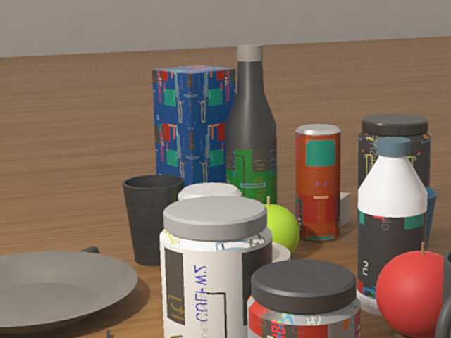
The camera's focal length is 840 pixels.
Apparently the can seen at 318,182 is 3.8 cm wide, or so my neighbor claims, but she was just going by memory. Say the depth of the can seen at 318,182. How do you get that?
Actual span ≈ 5.2 cm
Edges: (295, 183), (340, 183)
Span in the image = 340 - 295 = 45 px
Distance from the camera = focal length × actual span / span in the image = 840 × 5.2 / 45 = 97.1 cm
